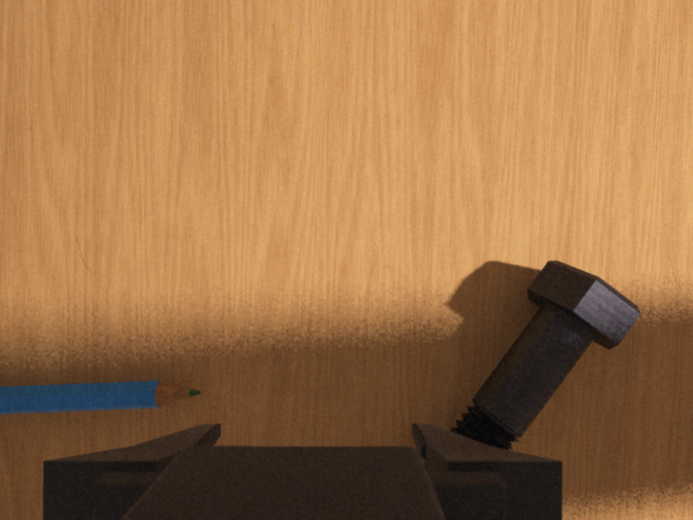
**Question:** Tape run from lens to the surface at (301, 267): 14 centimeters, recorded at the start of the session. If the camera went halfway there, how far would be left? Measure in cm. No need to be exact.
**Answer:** 7

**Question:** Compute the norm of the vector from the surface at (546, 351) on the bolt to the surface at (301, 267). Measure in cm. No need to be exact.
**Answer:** 8

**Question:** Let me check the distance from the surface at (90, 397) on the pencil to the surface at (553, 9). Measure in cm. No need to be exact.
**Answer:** 19

